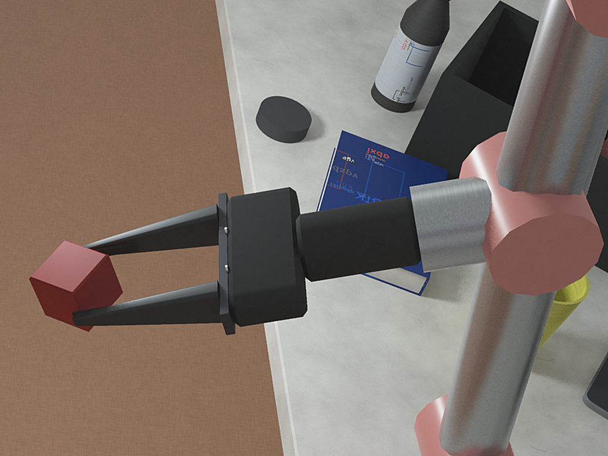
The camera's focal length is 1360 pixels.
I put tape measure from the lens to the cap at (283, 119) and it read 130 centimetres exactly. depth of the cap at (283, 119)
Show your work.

Distance ≈ 130.0 cm (given)
So the depth is 130.0 cm.
